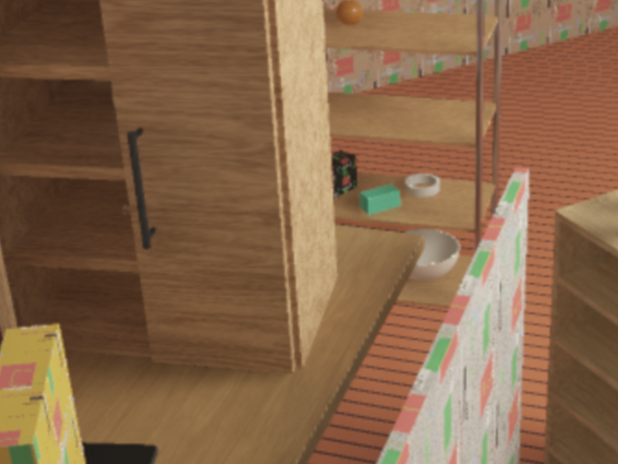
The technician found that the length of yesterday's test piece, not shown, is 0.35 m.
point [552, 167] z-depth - 3.81 m.
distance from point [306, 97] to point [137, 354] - 0.44 m.
